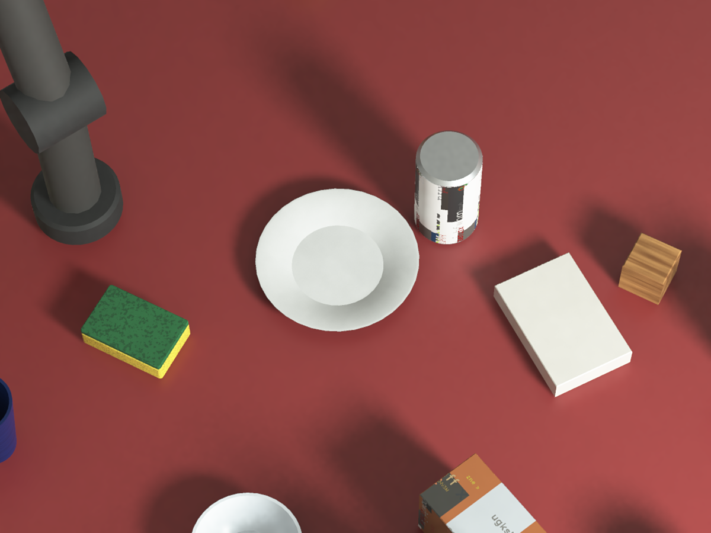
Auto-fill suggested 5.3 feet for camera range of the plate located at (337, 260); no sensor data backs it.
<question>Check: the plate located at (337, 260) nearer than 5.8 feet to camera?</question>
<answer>No</answer>
